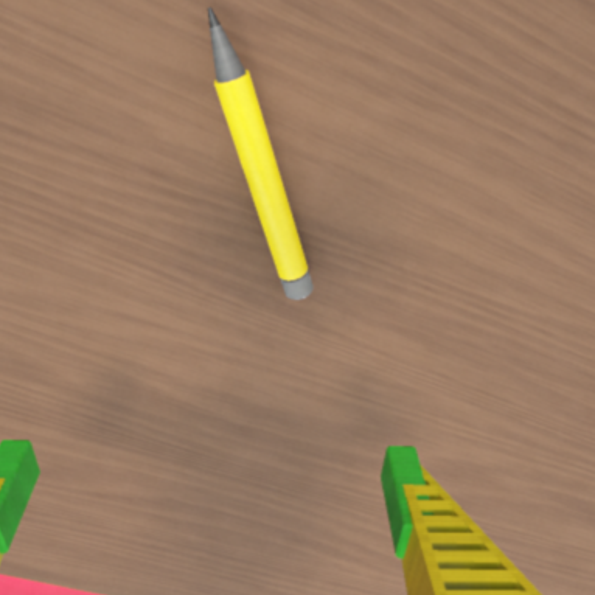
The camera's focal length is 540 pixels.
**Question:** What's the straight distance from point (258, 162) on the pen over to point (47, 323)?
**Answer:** approximately 9.8 cm

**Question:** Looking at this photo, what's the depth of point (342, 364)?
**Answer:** approximately 20.5 cm

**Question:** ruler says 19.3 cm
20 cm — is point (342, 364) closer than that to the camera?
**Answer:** yes

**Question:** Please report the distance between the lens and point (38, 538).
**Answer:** approximately 25 cm

